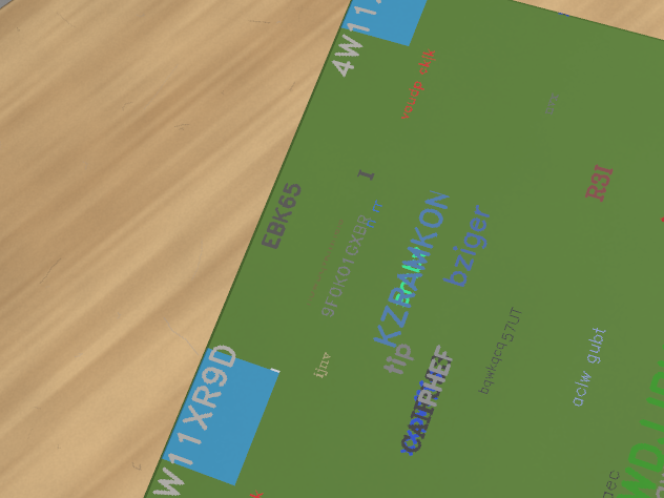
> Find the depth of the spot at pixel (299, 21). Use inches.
It's roughly 14.4 inches from the lens.
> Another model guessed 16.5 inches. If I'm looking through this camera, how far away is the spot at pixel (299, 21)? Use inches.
14.4 inches.
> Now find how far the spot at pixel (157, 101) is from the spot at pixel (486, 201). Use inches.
That's roughly 6.2 inches.
